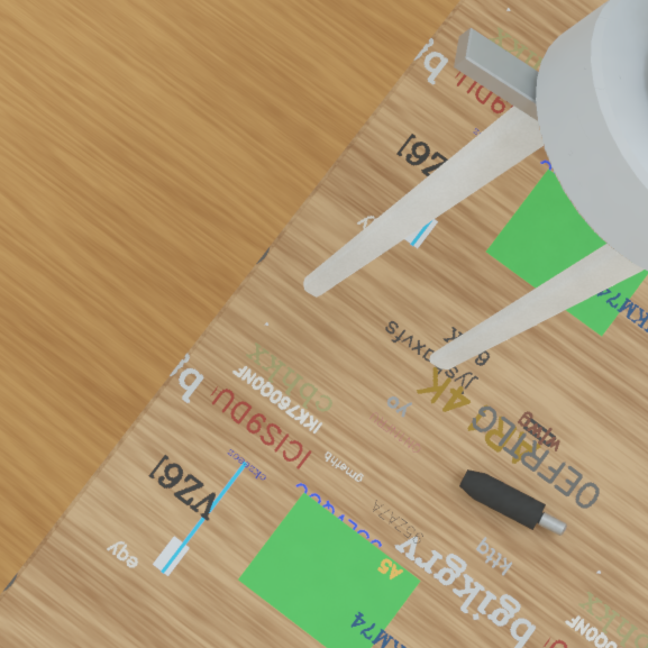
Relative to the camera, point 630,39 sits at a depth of 62.3 cm.
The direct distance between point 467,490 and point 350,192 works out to 12.9 cm.
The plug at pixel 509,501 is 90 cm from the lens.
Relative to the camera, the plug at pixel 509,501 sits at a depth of 90 cm.
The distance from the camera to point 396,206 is 68.6 cm.
